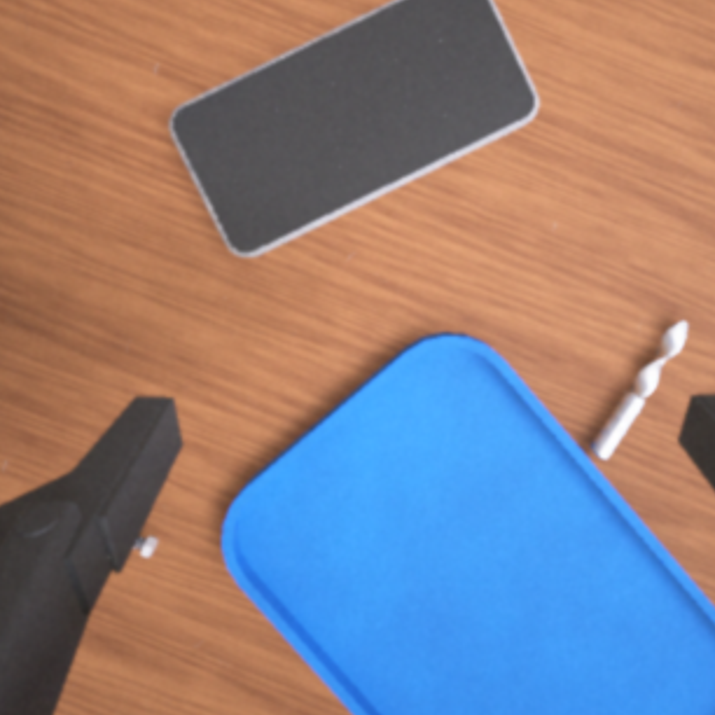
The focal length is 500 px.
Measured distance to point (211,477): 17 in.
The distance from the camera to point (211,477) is 17 in.
